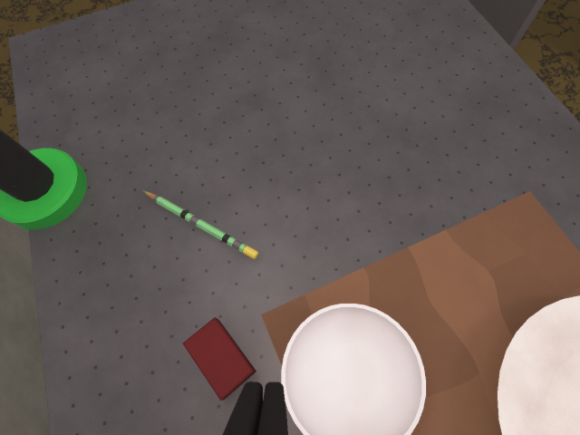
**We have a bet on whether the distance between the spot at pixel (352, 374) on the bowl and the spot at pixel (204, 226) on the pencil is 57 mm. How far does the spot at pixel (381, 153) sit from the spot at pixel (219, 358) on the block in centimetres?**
Roughly 26.4cm in a straight line.

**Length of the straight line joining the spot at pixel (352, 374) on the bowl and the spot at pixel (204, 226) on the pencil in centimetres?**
About 19.6cm.

